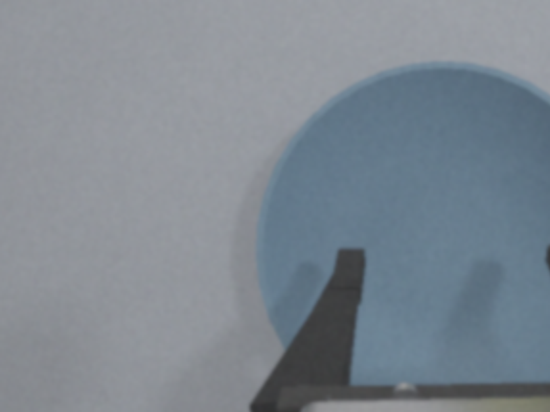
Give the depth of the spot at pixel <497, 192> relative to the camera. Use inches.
7.4 inches
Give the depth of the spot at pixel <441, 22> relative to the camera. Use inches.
8.5 inches
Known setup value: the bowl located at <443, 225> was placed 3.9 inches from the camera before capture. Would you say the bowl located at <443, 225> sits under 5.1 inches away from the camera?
Yes
